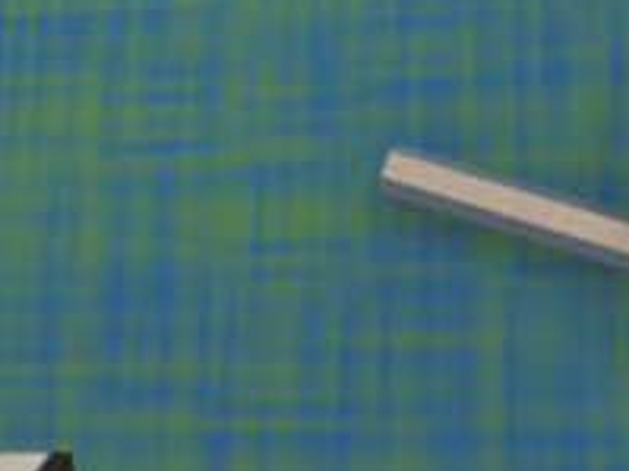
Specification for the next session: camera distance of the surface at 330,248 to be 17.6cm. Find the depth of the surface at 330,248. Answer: About 17.9cm
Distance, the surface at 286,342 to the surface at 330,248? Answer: About 1.7cm
